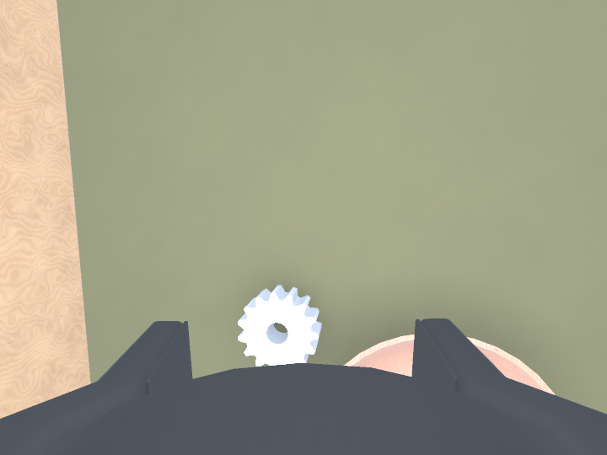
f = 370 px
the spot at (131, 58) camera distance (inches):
9
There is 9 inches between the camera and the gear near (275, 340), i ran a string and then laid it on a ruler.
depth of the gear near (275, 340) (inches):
9
